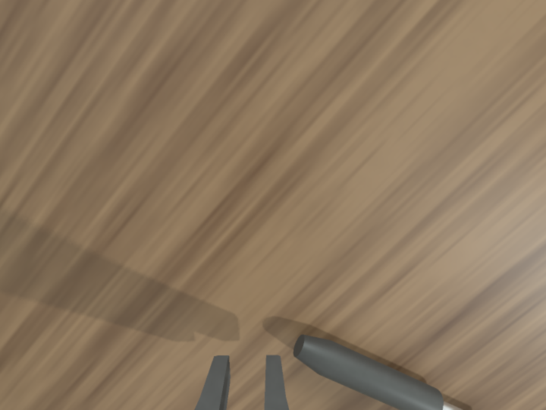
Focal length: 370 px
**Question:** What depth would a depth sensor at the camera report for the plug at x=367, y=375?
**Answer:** 8.5 centimetres.

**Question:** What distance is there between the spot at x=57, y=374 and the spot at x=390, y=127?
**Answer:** 9.9 centimetres.

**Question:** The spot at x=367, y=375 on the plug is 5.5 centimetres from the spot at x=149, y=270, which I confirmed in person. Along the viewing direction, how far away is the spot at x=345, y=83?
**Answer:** 7.2 centimetres.

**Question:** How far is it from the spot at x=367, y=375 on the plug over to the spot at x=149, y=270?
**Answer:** 5.5 centimetres.

